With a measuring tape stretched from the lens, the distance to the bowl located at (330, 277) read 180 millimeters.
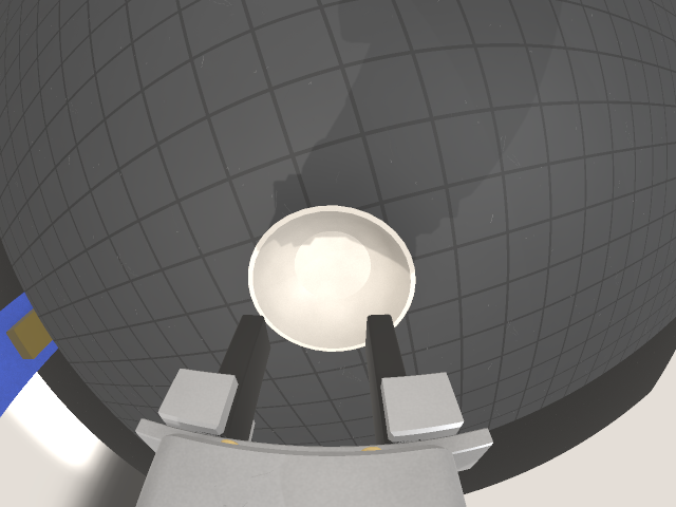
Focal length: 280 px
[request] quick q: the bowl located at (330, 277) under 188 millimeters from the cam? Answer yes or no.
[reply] yes
